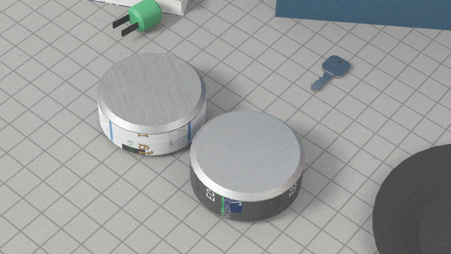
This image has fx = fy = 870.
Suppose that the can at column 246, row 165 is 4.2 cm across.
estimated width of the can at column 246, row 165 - 4.2 cm.
